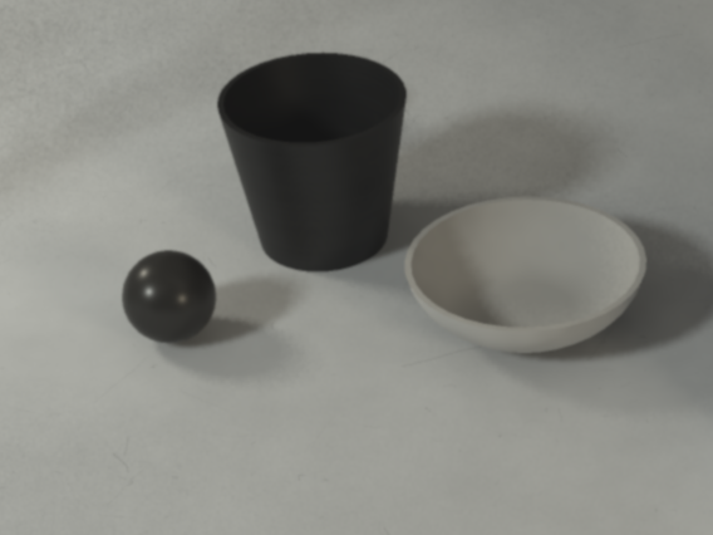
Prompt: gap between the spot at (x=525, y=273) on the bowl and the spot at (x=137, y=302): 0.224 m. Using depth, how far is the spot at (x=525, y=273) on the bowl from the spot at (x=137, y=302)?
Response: It comes to 0.224 m.

